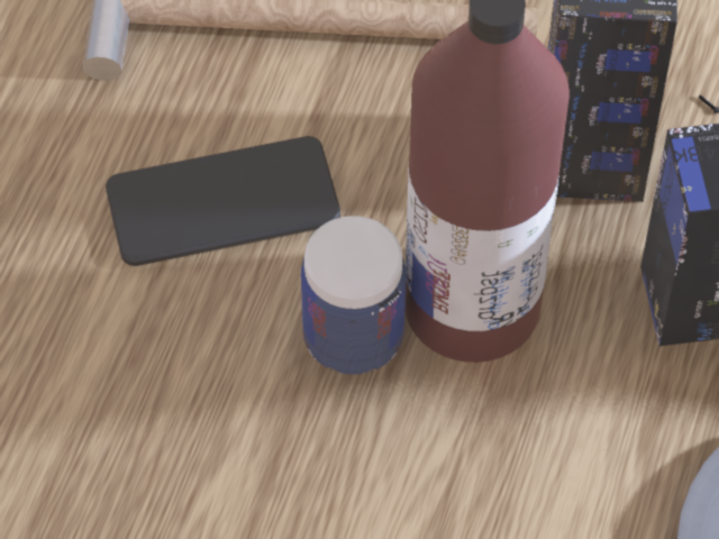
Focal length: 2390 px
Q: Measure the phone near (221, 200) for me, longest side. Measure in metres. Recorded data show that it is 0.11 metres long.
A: 0.11 metres
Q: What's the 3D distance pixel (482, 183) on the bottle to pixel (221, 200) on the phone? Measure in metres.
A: 0.21 metres
